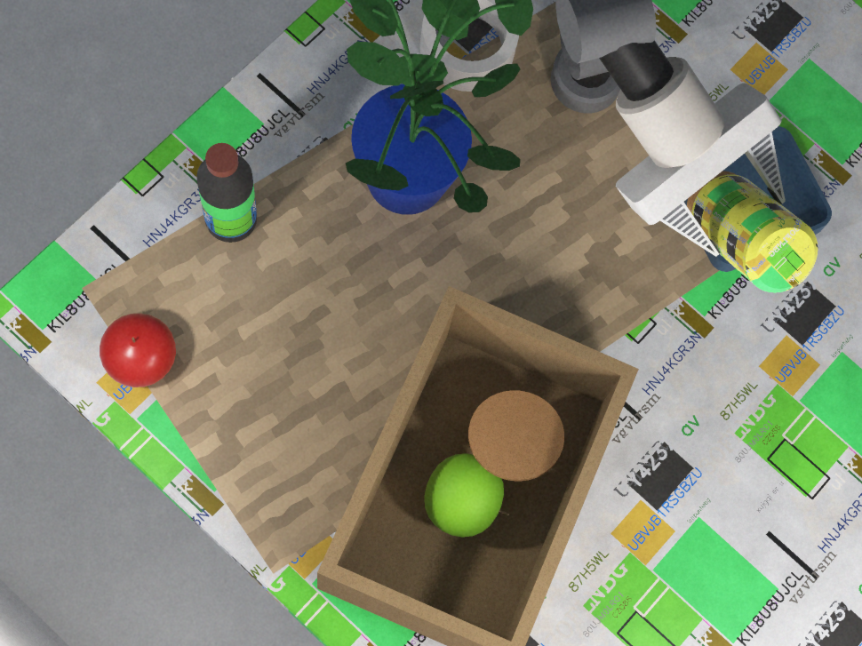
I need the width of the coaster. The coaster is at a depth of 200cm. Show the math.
Distance from the camera = 200.0 cm (given)
Opposite edges: (468, 435), (563, 435)
Size in the image = 563 - 468 = 95 px
Focal length ≈ 1680 px
Real size = distance from the camera · size in the image / focal length = 200.0 · 95 / 1680 = 11.3 cm
